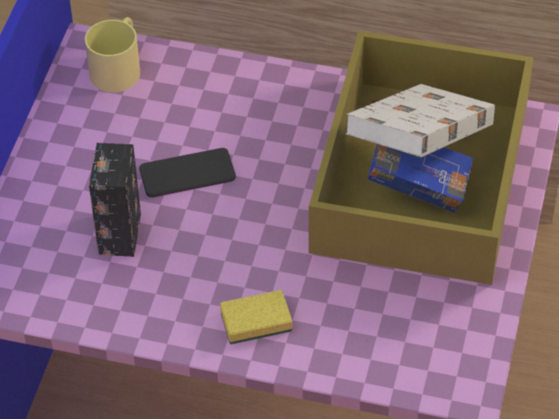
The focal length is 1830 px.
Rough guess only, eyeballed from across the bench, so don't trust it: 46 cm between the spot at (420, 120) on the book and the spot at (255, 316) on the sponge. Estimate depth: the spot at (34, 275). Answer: about 294 cm
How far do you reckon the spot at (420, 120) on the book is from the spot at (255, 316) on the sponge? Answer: about 41 cm
